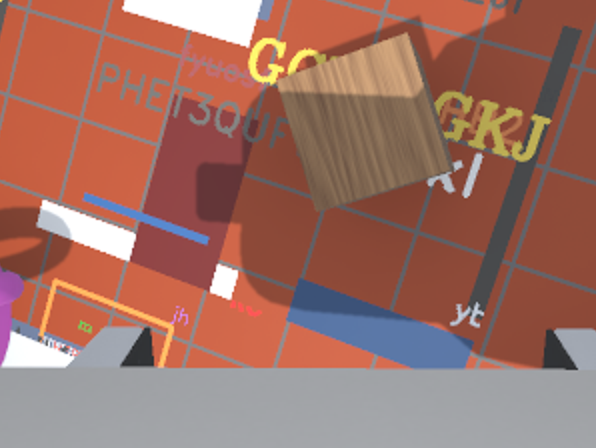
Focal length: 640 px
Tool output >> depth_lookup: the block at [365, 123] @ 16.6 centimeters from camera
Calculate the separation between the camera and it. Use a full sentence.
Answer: The depth at the block at [365, 123] is 16.6 centimeters.
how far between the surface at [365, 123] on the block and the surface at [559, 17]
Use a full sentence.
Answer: Measured point to point, the surface at [365, 123] on the block and the surface at [559, 17] are 7.2 centimeters apart.
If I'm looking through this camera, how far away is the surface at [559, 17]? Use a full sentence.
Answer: The camera sees the surface at [559, 17] at a depth of 18.4 centimeters.
